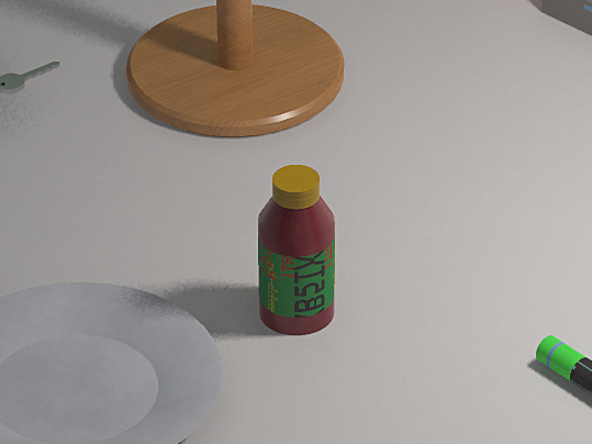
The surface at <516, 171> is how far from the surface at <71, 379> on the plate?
The vector from the surface at <71, 379> on the plate to the surface at <516, 171> has a length of 1.2 feet.
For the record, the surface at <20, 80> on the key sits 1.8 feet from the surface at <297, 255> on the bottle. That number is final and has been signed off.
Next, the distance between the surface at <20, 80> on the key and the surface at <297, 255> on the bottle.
The Euclidean distance from the surface at <20, 80> on the key to the surface at <297, 255> on the bottle measures 1.8 feet.
